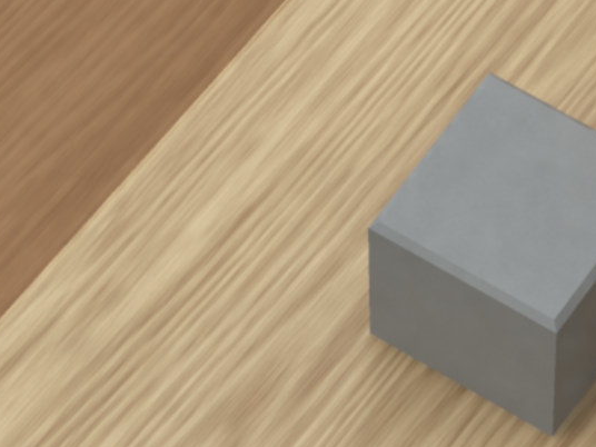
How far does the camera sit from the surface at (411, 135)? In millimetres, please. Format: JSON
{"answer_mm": 1002}
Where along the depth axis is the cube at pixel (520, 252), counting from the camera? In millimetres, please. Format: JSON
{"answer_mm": 943}
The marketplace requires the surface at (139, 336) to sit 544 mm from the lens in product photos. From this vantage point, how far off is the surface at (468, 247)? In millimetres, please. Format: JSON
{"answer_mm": 944}
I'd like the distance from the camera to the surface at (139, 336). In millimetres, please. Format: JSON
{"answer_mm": 981}
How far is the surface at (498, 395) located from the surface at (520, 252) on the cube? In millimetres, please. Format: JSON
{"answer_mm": 35}
